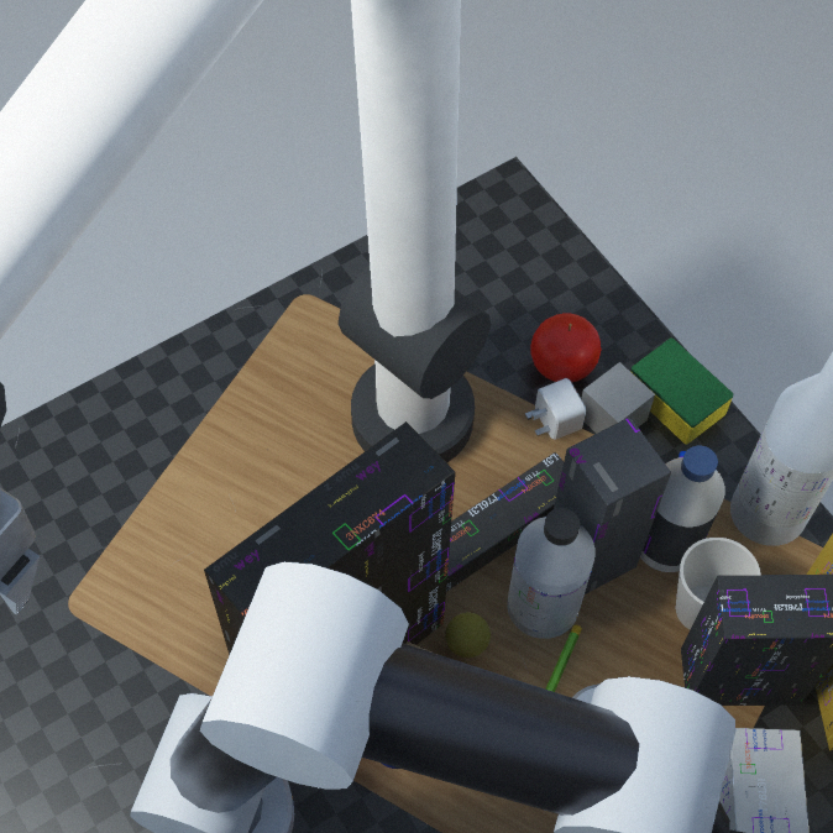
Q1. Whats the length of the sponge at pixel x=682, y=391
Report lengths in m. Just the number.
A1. 0.1

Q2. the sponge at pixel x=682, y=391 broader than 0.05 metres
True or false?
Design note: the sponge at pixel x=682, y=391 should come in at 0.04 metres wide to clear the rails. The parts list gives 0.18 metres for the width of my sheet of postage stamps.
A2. True

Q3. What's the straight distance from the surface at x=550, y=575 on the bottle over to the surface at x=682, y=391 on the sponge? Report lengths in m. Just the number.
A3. 0.31

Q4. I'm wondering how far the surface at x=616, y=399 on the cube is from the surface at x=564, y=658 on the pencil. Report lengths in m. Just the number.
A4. 0.27

